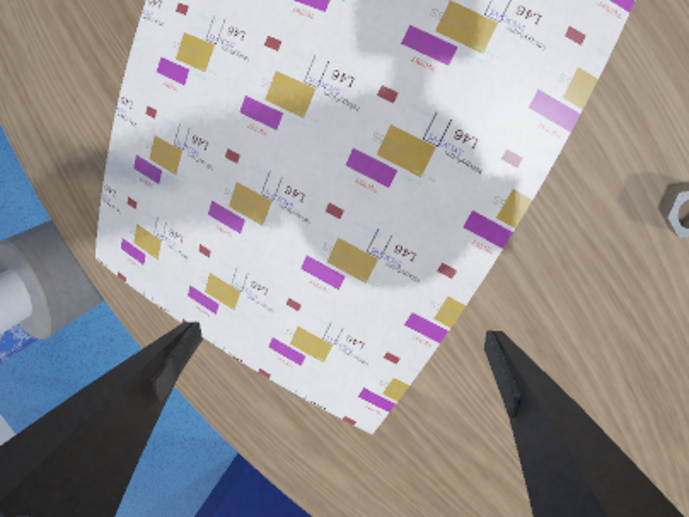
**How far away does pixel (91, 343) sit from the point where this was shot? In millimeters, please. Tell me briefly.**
The distance from the camera to pixel (91, 343) is 1692 millimeters.

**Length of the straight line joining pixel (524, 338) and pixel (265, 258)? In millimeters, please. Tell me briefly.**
Measured point to point, pixel (524, 338) and pixel (265, 258) are 130 millimeters apart.

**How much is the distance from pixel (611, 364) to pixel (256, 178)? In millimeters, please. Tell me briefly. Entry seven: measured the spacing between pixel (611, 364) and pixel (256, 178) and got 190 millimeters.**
Going straight from pixel (611, 364) to pixel (256, 178) covers 190 millimeters.

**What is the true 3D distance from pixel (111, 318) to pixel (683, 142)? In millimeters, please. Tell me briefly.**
The distance from pixel (111, 318) to pixel (683, 142) is 1800 millimeters.

